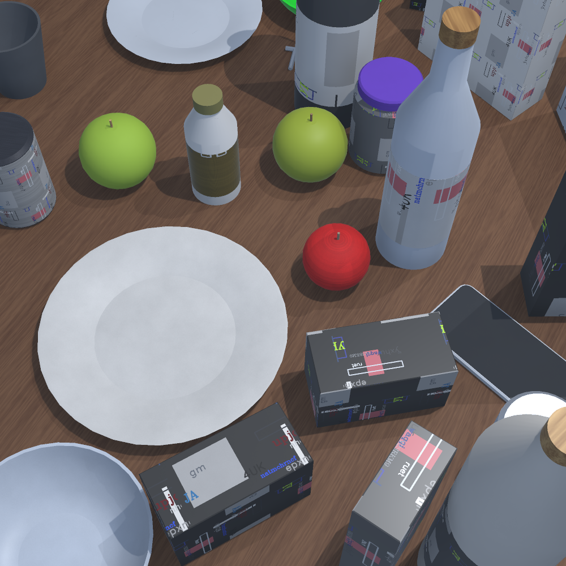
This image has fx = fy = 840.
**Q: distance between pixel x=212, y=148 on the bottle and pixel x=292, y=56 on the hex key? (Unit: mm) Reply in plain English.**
Estimated: 260 mm.

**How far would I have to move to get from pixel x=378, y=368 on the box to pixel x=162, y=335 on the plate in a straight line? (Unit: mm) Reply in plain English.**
Just about 230 mm.

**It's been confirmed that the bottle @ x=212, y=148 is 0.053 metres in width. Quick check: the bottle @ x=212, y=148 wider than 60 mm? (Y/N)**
N.

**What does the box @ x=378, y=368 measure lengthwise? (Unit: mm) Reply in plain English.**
It's 137 mm long.

